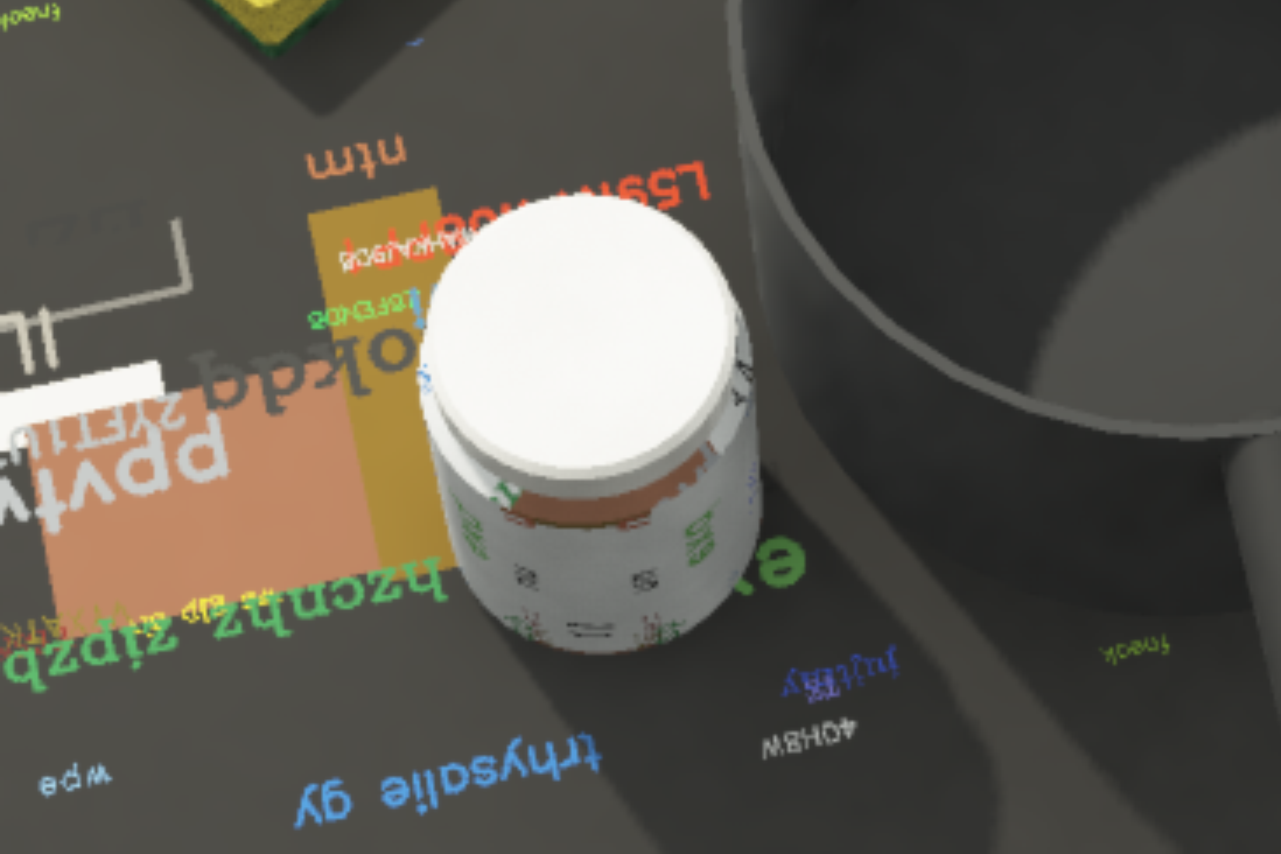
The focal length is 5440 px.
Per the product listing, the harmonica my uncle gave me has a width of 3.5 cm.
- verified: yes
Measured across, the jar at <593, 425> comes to 7 cm.
